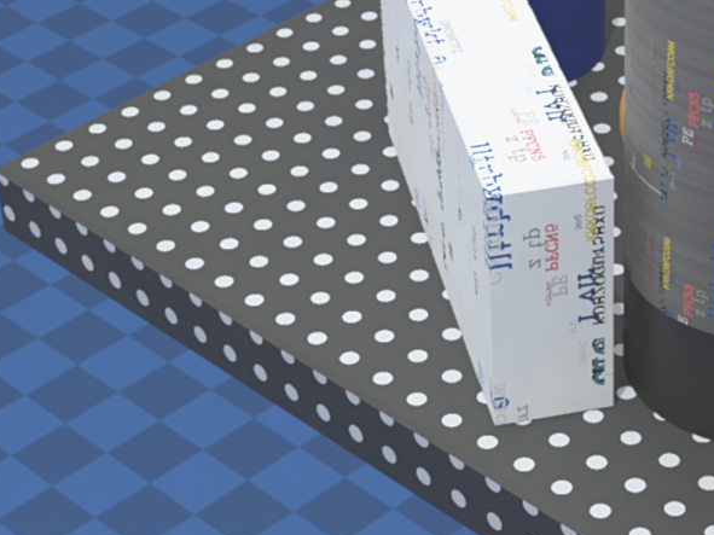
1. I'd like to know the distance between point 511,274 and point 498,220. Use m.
0.02 m.
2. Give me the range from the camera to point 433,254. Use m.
0.778 m.
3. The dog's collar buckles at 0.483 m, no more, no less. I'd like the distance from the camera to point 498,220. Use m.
0.661 m.
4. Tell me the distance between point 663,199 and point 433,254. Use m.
0.136 m.
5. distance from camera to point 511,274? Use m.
0.673 m.
